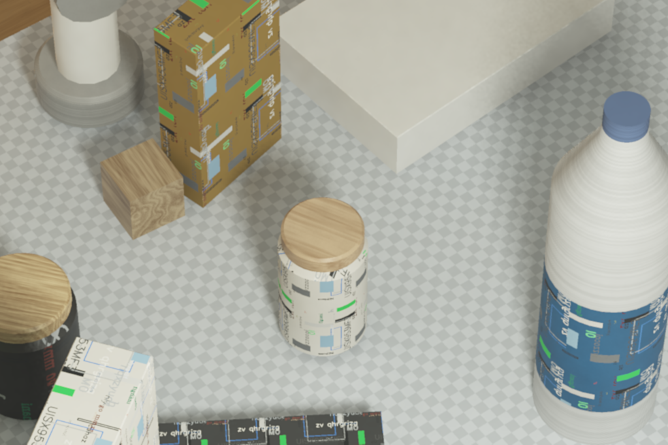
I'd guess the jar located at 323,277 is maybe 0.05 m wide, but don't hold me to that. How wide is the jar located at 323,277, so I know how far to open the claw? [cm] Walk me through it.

Distance ≈ 214.2 cm
Edge pixels: (278, 276), (367, 276)
Size in the image = 367 − 278 = 89 px
Focal length ≈ 3040 px
Real size = distance × size in the image ÷ focal length = 214.2 × 89 ÷ 3040 = 6.3 cm
